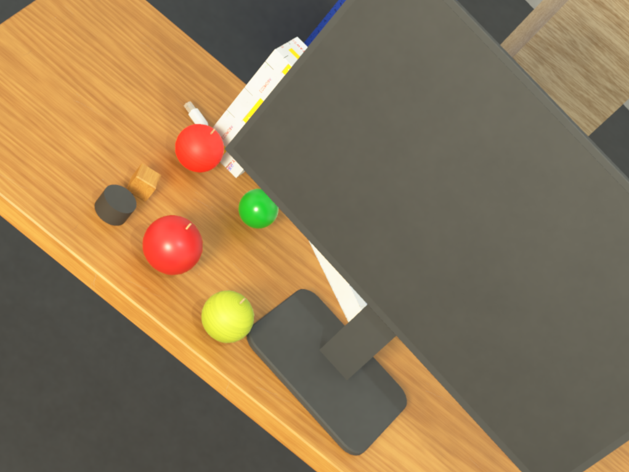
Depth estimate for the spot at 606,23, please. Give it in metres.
3.41 m.

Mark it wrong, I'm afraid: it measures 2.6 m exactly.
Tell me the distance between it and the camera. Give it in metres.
2.6 m.

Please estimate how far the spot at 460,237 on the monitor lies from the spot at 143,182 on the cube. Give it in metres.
0.33 m.

